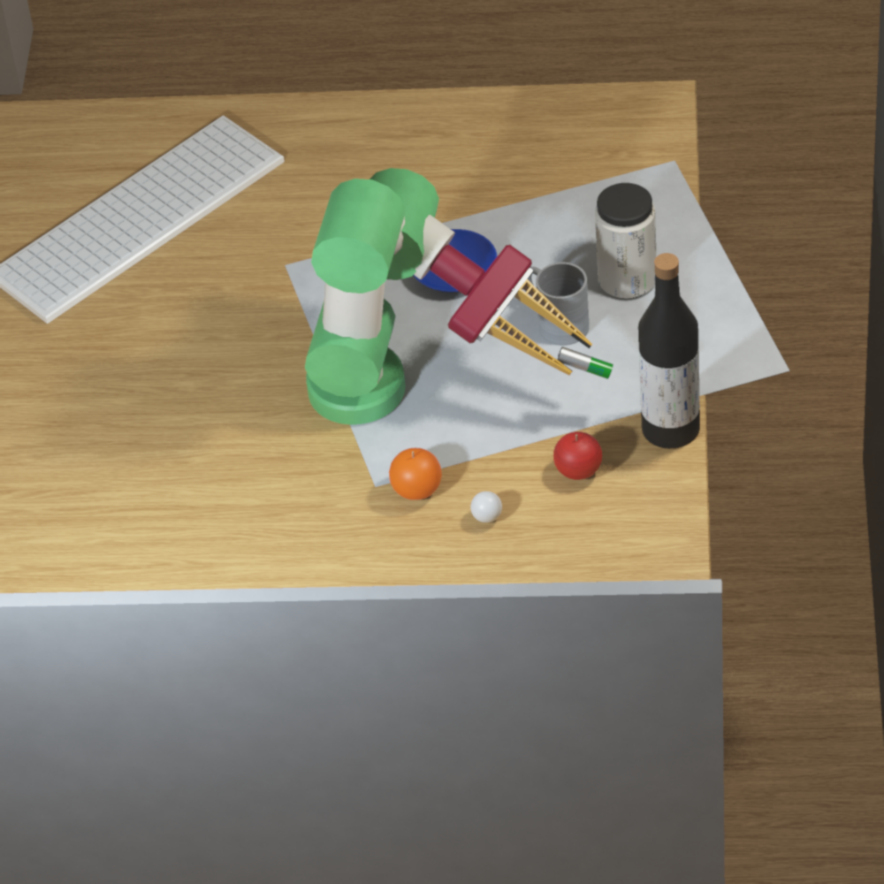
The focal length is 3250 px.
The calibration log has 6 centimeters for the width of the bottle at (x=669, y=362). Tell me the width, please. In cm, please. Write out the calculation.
Real span = 6.0 cm (given)
Answer: 6.0 cm
